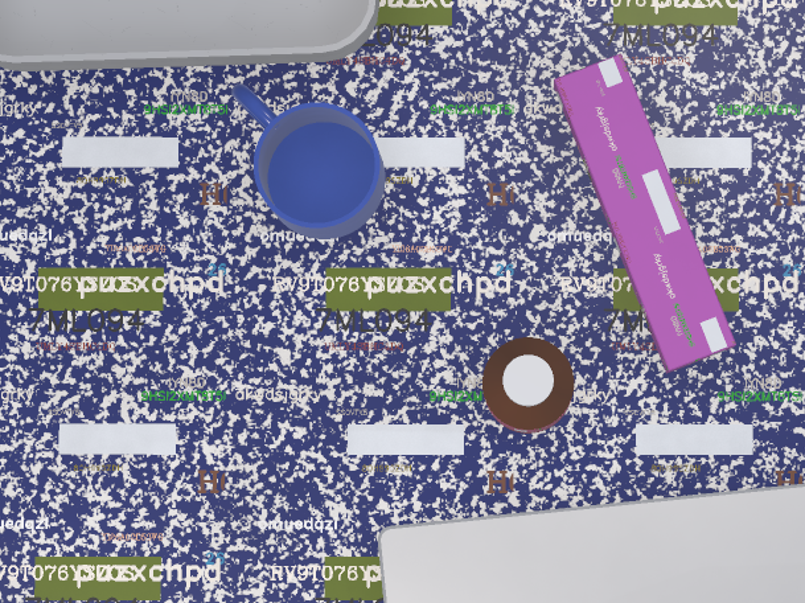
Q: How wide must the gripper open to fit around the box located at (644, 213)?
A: Around 0.05 metres
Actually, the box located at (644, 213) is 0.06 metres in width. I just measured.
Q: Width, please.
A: 0.06 metres
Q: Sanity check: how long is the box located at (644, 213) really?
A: Around 0.26 metres
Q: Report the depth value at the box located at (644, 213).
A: Around 2.86 metres
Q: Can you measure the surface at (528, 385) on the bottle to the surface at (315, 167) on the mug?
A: Around 0.31 metres
